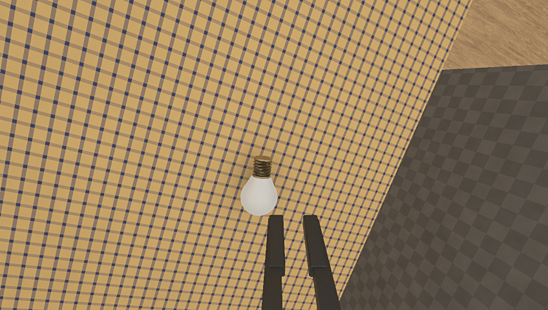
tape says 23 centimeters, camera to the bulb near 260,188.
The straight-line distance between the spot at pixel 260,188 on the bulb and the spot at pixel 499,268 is 53.4 centimeters.
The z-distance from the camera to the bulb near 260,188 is 23 centimeters.
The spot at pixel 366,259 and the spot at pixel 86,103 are 80.7 centimeters apart.
